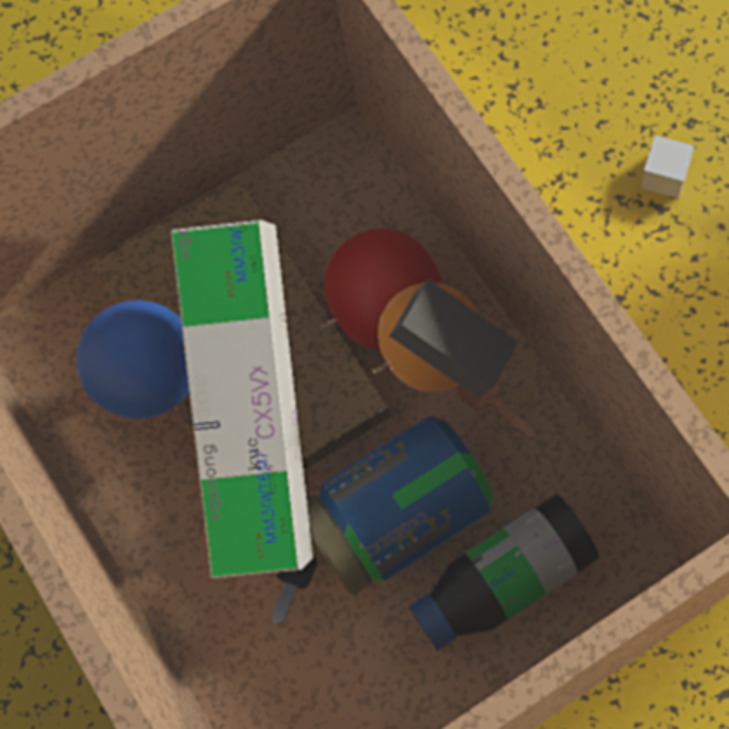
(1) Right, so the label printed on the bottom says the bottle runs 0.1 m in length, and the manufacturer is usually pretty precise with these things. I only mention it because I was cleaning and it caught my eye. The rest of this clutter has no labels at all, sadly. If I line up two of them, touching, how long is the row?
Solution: Going by the figure you gave, it's 0.2 m.
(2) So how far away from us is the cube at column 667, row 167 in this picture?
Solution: Depth: 0.824 m.
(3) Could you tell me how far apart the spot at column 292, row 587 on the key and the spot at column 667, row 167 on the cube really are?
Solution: It comes to 0.326 m.
